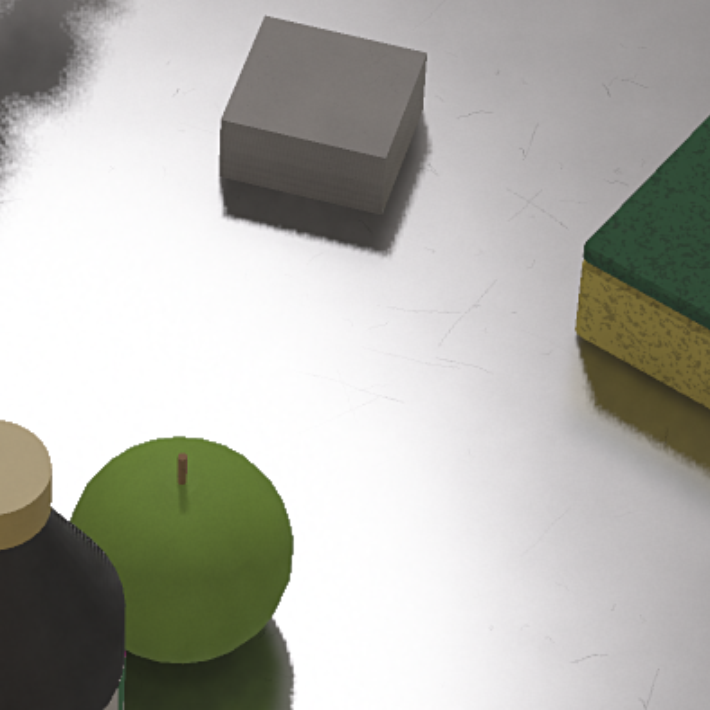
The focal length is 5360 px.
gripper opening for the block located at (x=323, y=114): 0.2ft
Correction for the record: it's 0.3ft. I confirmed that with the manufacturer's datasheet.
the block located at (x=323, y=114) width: 0.3ft
